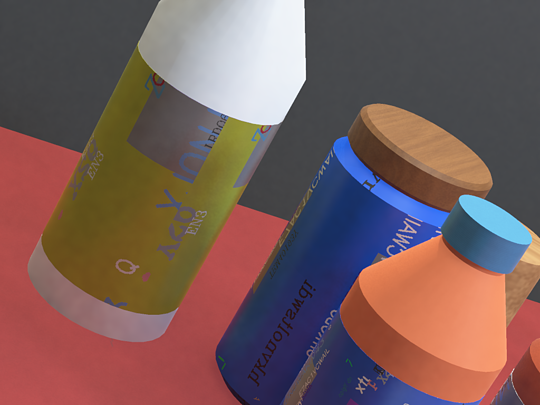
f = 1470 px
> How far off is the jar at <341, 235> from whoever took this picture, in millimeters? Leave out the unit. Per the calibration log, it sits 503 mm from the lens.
503
